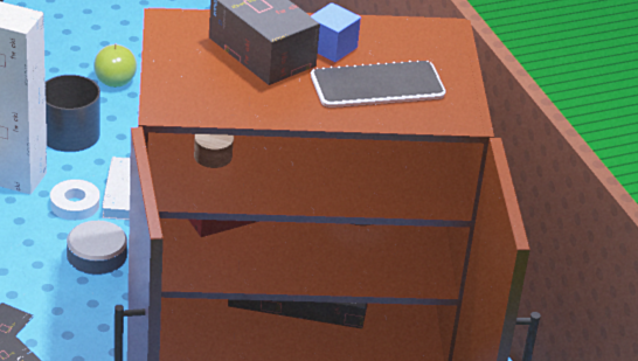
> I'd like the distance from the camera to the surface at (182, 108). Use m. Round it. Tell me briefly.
About 2.1 meters.
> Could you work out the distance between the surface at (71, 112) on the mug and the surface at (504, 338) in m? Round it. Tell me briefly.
~0.9 meters
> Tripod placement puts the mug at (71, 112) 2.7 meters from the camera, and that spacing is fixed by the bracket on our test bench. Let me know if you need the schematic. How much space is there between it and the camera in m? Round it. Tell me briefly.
2.7 meters, as you mentioned.
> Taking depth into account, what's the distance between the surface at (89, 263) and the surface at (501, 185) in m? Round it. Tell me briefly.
0.7 meters
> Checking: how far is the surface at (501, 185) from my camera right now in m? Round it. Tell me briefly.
2.1 meters from the camera.
